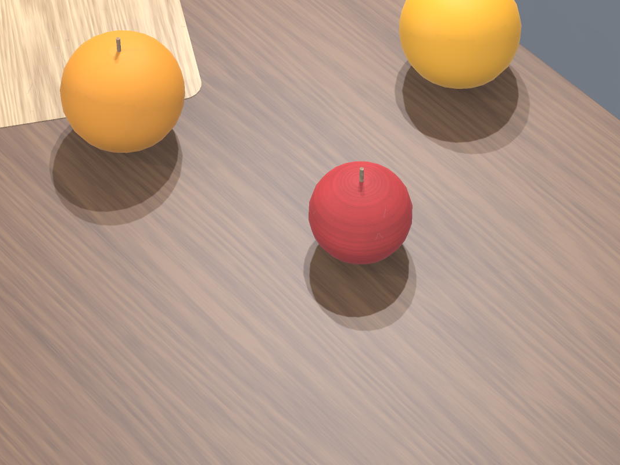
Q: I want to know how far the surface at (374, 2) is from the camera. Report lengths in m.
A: 1.5
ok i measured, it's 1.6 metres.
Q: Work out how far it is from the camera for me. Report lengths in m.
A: 1.6
